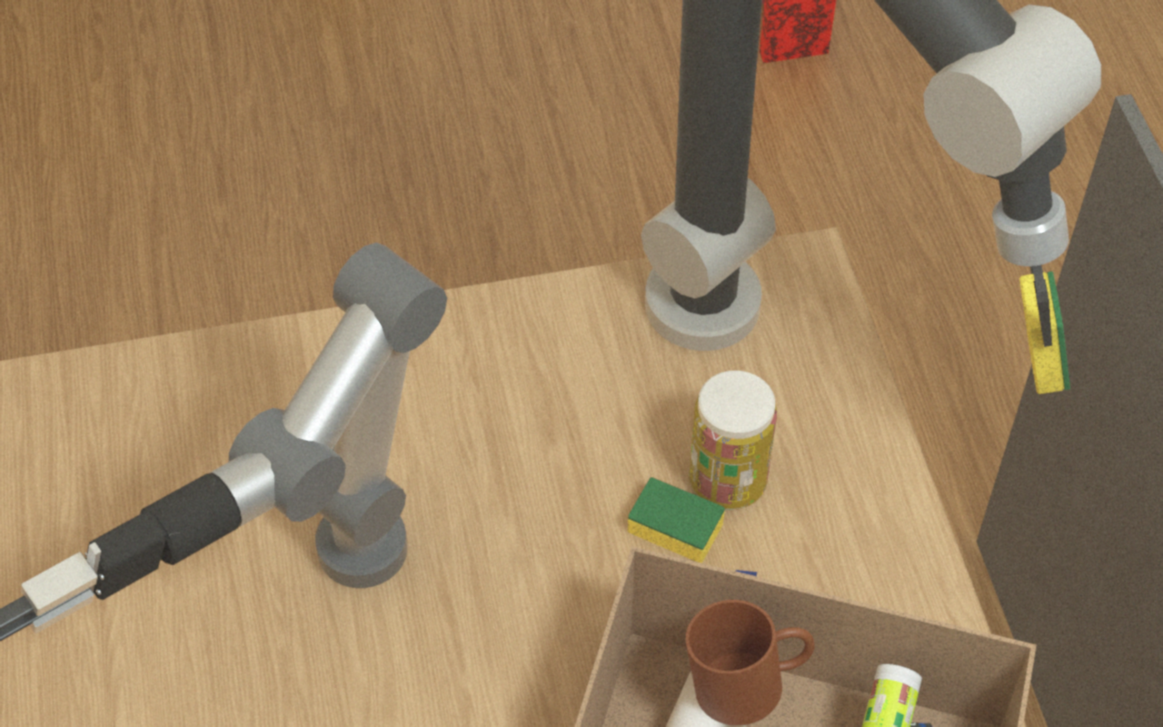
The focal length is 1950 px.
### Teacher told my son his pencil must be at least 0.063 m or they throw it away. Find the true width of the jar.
Approx. 0.08 m

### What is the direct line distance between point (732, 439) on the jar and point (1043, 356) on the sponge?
Approx. 0.35 m

